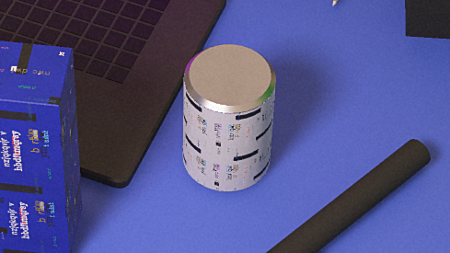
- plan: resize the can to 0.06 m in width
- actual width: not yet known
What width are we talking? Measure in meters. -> 0.07 m
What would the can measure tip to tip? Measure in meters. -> 0.13 m
